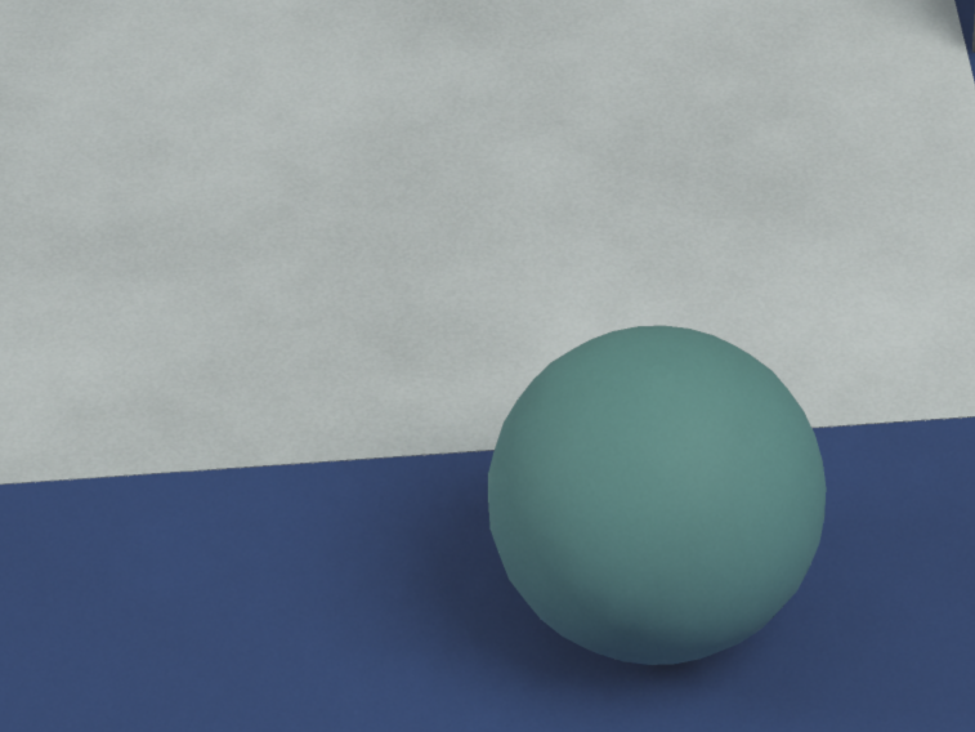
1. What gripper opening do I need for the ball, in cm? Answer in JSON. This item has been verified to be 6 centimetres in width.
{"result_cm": 6}
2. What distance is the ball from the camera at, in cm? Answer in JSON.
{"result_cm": 100.5}
